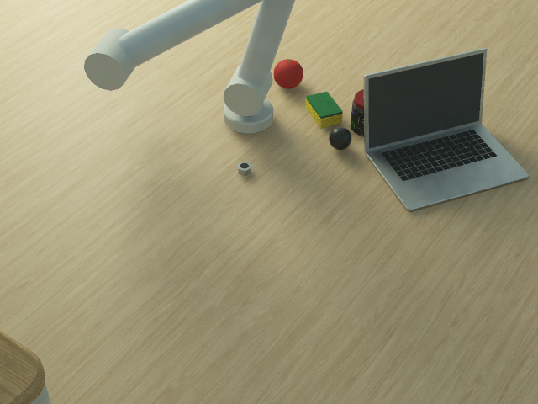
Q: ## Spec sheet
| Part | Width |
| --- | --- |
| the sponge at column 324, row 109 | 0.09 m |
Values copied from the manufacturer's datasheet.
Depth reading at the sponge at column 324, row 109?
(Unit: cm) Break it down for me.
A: Real span ~ 9.0 cm (from the question)
Endpoints: (313, 117), (334, 101)
Span in pixels = sqrt((334 - 313)**2 + (117 - 101)**2) = 26 px
Focal length ~ 850 px
Distance = focal length * real span / span in pixels = 850 * 9.0 / 26 = 294.2 cm
